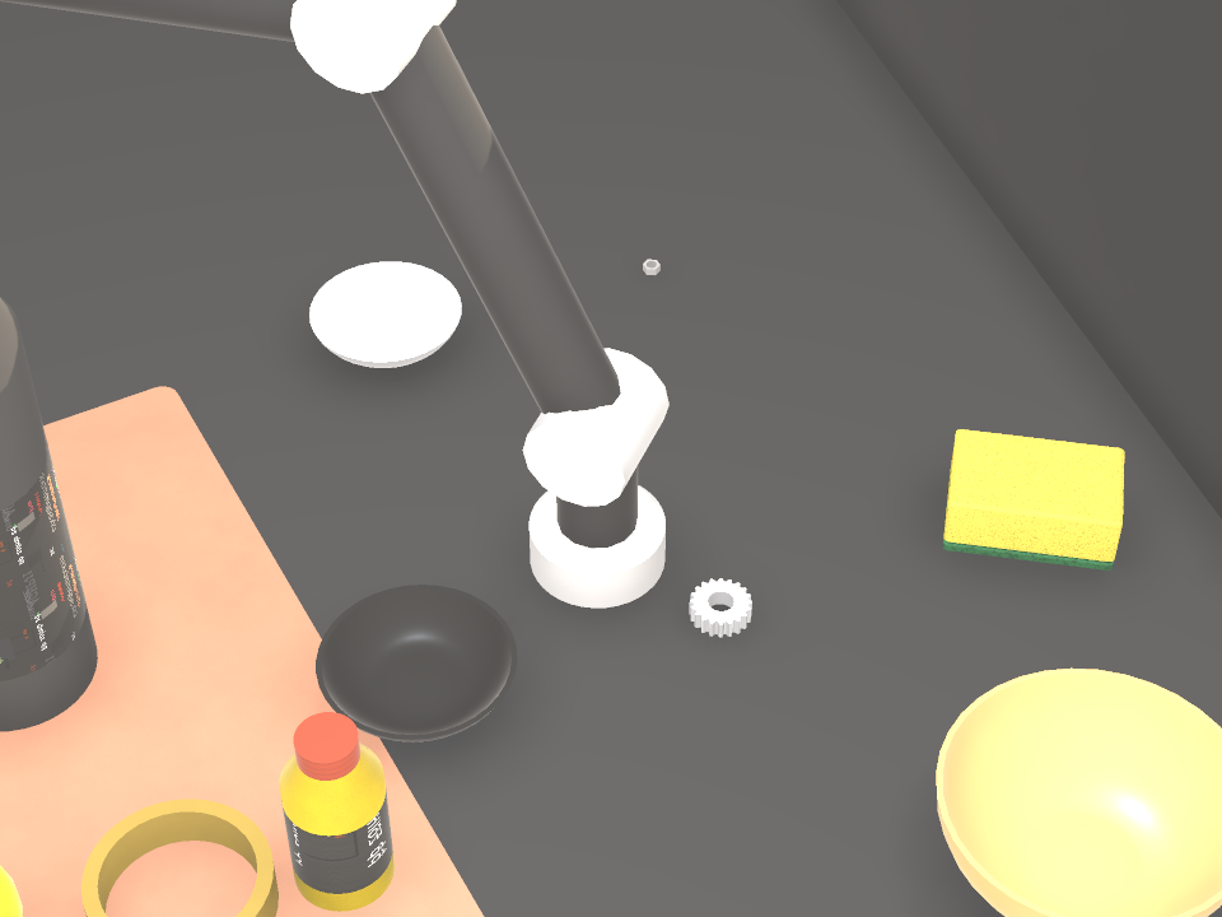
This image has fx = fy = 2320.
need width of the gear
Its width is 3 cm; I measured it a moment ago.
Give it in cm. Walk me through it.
True size ≈ 3.0 cm (as stated)
So the width is 3.0 cm.
